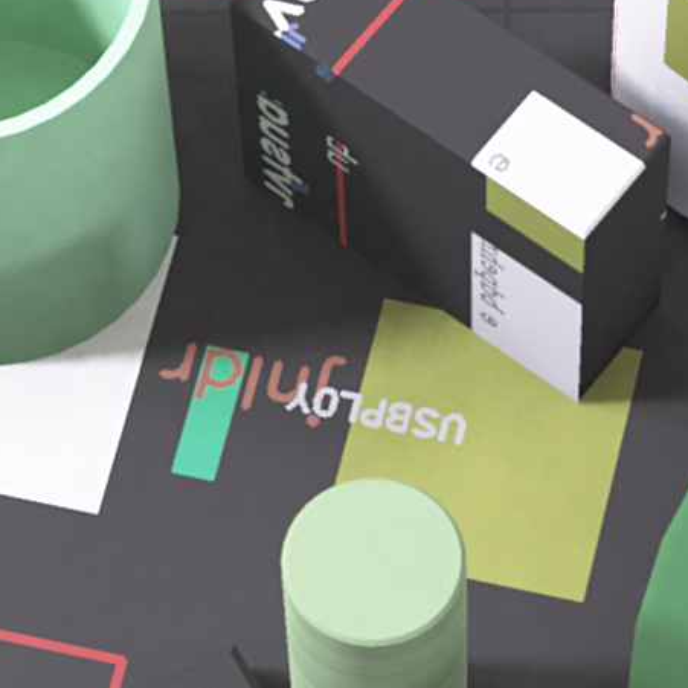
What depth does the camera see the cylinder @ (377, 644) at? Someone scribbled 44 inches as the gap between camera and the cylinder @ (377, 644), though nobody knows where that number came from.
36.1 inches
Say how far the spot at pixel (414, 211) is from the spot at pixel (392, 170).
0.5 inches
